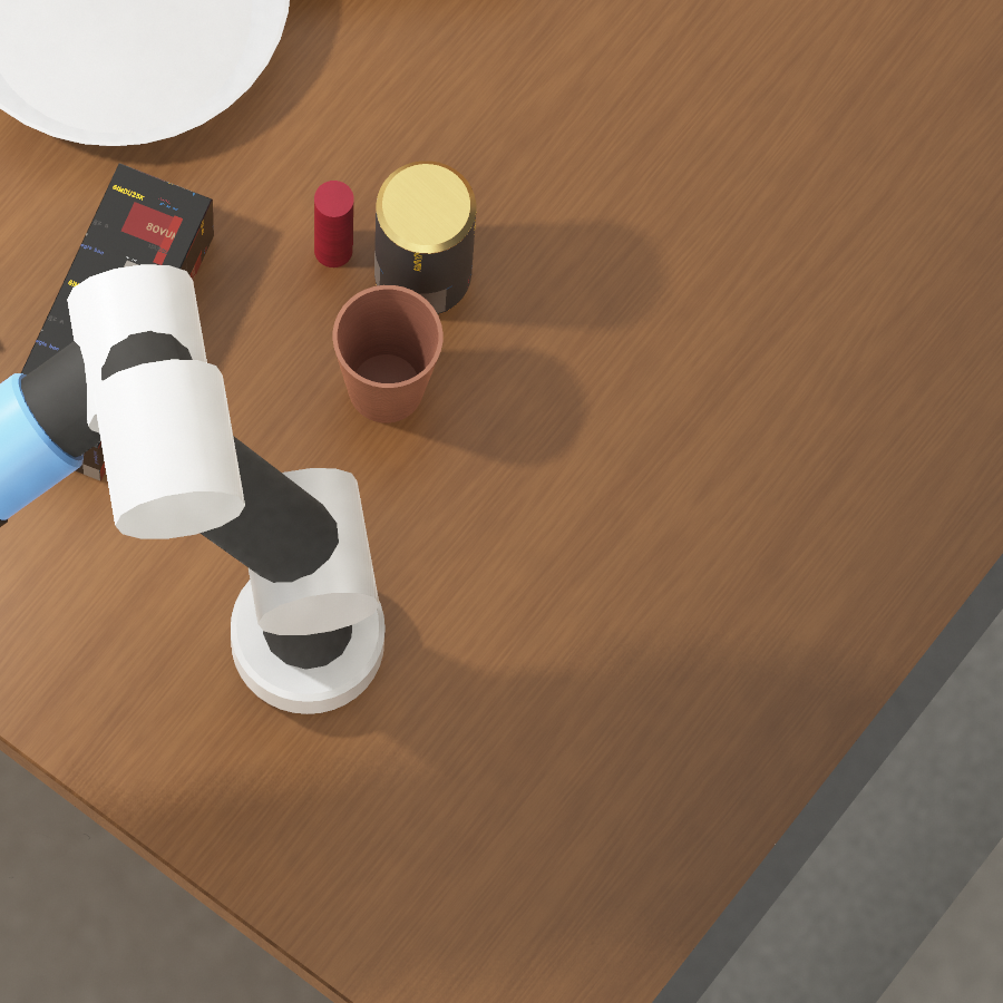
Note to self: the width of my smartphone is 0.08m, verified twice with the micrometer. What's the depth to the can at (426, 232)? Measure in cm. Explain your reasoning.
True size ≈ 6.5 cm
Endpoints: (376, 235), (474, 238)
Size in the image = sqrt((474 - 376)^2 + (238 - 235)^2) = 98 px
Focal length ≈ 5610 px
Distance = focal length * true size / size in the image = 5610 * 6.5 / 98 = 372.1 cm
